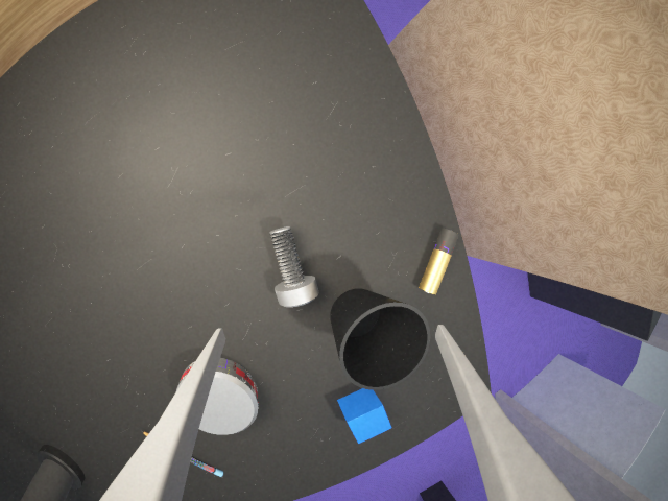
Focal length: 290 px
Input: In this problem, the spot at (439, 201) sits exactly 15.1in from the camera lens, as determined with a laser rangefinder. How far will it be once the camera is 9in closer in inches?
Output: 6.1in
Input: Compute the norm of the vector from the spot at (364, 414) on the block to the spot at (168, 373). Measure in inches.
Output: 10.8in
